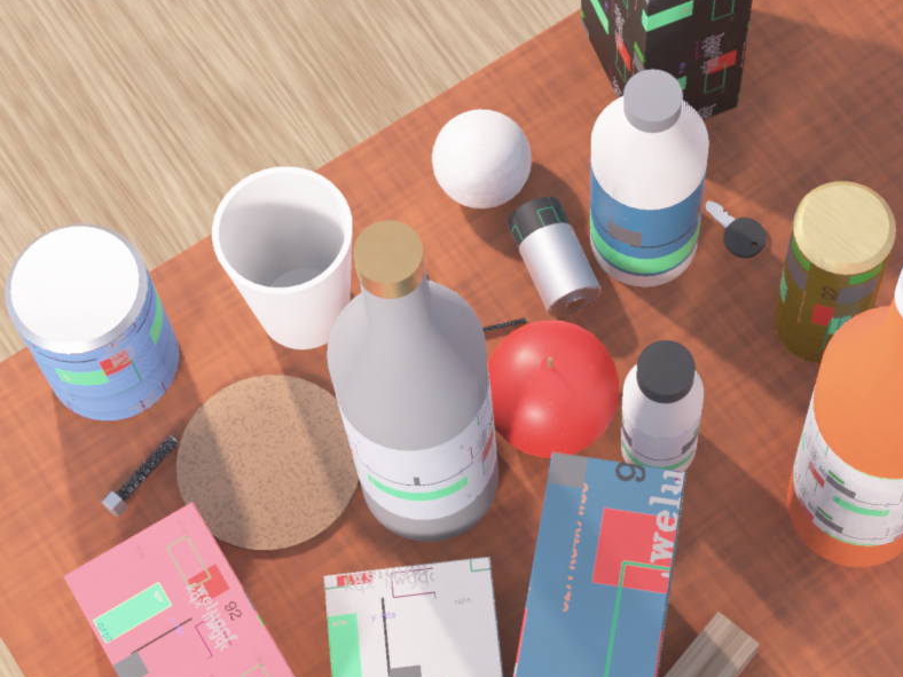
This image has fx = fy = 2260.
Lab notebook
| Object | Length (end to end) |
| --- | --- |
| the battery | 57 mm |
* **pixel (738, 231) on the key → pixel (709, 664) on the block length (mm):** 219
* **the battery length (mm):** 57
